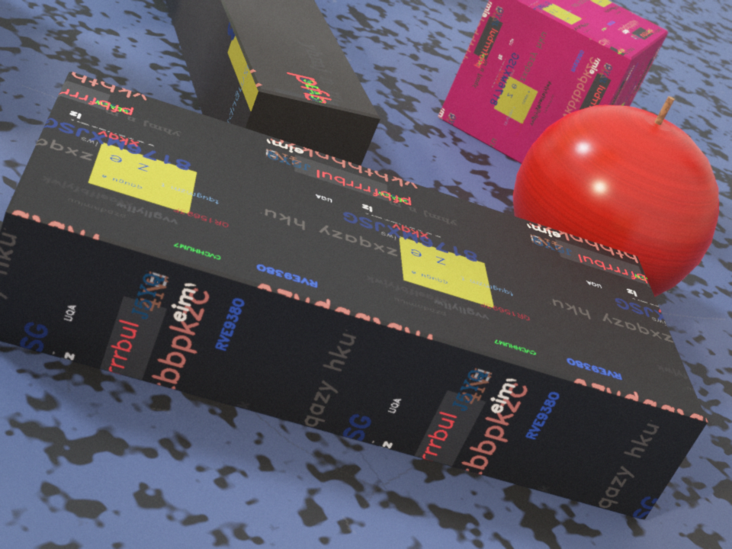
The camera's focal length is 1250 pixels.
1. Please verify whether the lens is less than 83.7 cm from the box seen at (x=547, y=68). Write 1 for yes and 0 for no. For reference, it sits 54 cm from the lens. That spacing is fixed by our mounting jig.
1
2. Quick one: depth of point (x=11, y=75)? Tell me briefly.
Depth: 45.1 cm.
